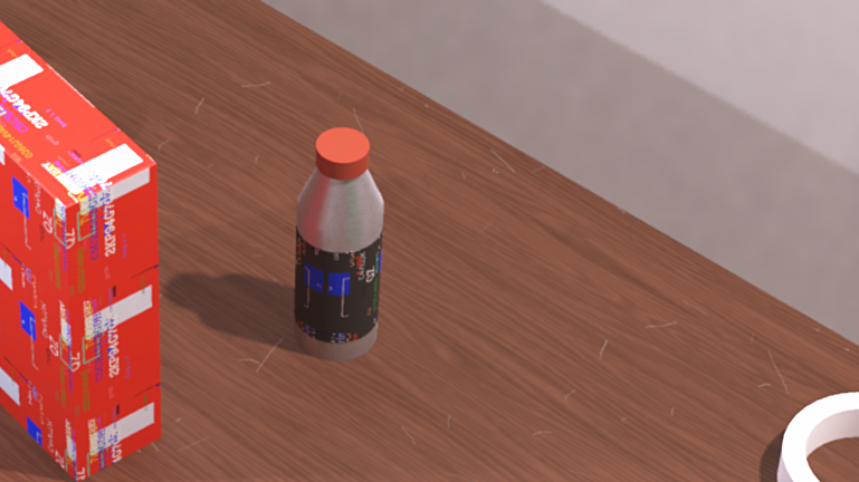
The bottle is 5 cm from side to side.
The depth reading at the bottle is 185 cm.
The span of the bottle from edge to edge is 5 cm.
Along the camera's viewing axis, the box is 174 cm out.
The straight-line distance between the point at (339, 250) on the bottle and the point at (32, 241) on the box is 20 cm.
